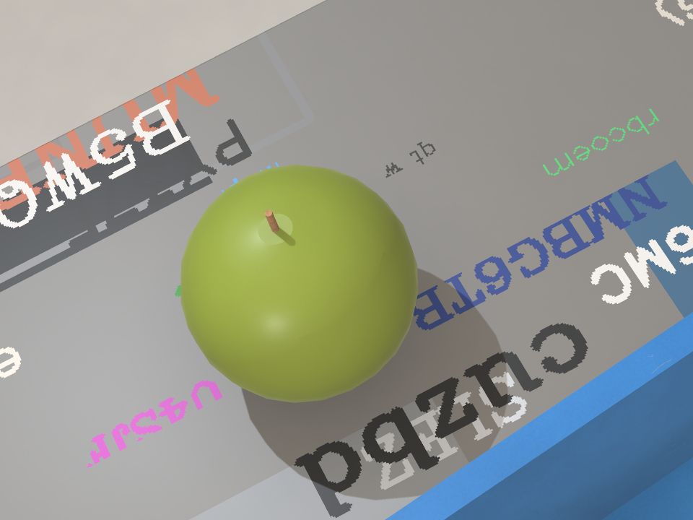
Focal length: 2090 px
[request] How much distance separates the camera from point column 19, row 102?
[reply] 176cm.
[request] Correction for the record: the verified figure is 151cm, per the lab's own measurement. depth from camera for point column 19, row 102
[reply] 151cm.
